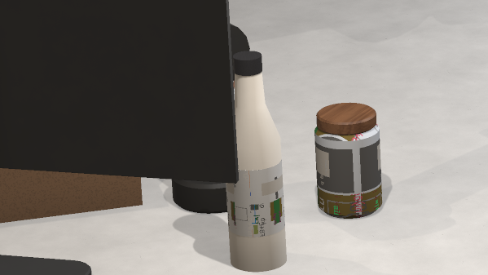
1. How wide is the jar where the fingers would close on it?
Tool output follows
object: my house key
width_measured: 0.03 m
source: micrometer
0.07 m.
